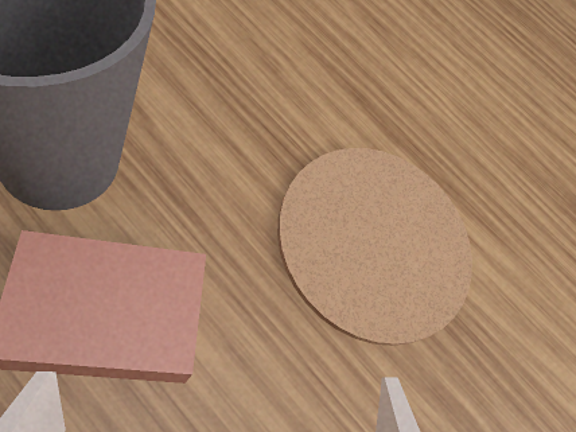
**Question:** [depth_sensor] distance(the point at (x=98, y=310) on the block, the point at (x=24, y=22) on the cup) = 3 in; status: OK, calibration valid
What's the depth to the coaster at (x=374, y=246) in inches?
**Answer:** 7

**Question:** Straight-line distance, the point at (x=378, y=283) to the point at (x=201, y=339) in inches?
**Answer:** 2

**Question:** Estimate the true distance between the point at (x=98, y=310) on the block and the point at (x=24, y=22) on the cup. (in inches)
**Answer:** 3

